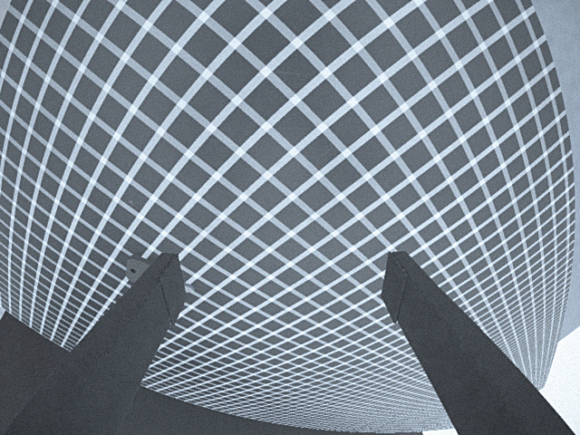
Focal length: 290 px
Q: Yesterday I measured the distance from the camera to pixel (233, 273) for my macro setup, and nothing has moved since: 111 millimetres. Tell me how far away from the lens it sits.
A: The distance from the camera to pixel (233, 273) is 111 millimetres.
